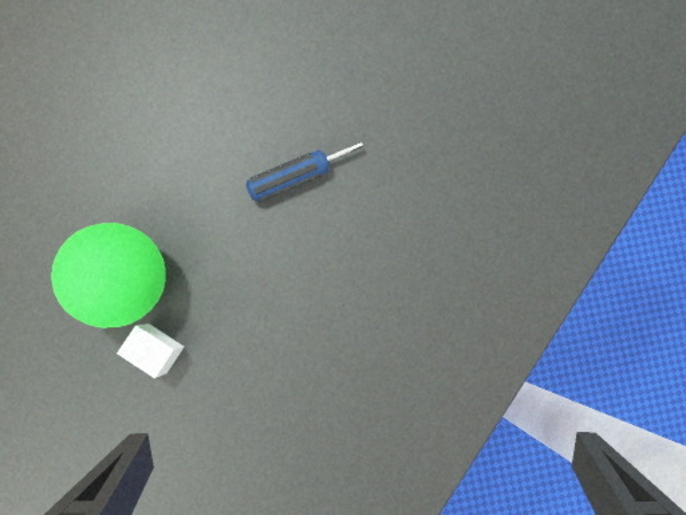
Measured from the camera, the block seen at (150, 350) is 38.1 cm away.
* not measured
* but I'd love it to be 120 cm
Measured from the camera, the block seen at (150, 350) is 38.1 cm away.
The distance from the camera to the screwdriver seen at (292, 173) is 40.2 cm.
